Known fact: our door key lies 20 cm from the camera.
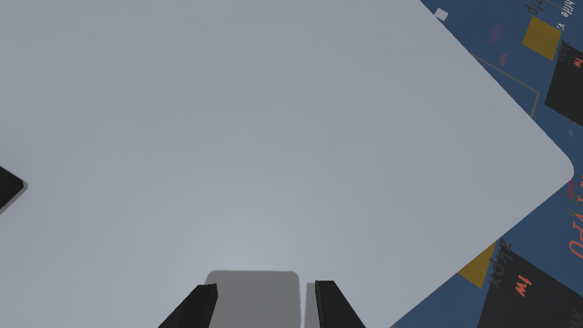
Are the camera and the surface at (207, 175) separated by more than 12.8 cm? yes
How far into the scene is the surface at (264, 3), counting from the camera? approximately 20.9 cm
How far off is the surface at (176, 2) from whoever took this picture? approximately 19.7 cm
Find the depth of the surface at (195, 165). approximately 15.4 cm
